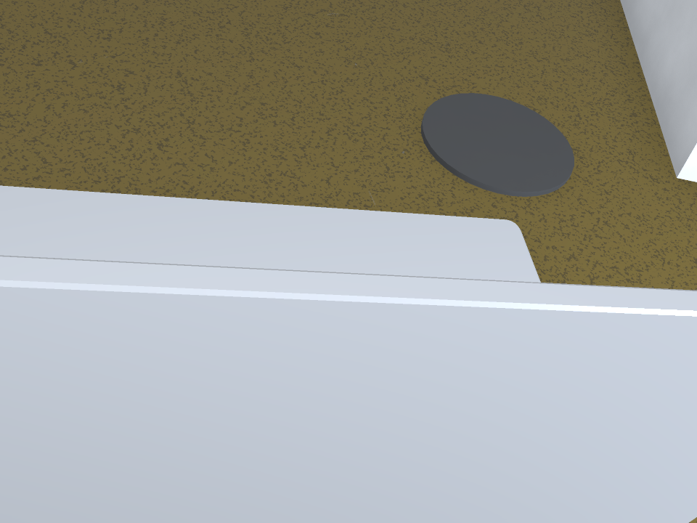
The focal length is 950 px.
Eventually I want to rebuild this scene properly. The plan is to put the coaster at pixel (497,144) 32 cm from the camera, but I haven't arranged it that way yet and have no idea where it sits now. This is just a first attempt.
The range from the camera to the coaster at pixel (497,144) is 61.6 cm.
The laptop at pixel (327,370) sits 24.4 cm from the camera.
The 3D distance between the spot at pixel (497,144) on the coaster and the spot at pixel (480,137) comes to 1.2 cm.
